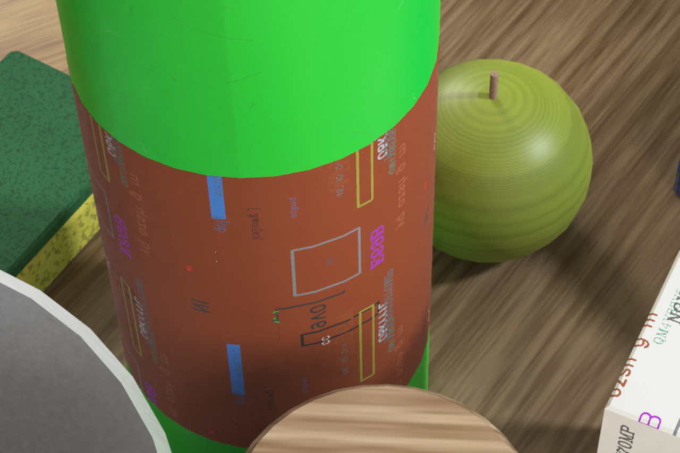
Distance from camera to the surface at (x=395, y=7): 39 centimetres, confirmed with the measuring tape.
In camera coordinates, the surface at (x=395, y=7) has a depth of 39 centimetres.
